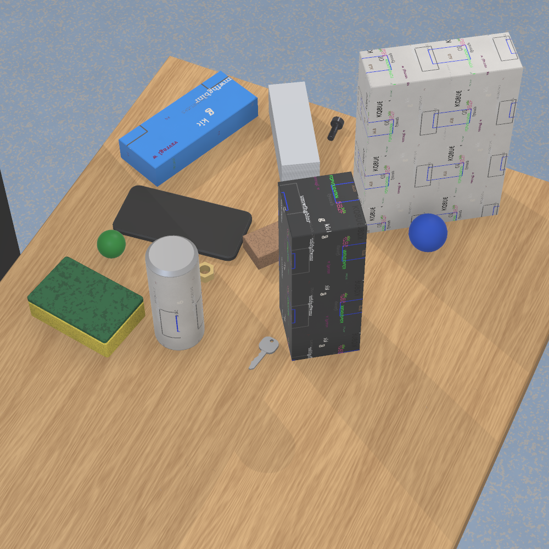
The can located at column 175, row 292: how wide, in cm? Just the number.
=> 5
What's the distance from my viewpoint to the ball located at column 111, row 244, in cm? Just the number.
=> 157
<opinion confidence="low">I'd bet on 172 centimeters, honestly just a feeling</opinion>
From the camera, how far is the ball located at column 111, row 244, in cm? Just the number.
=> 157
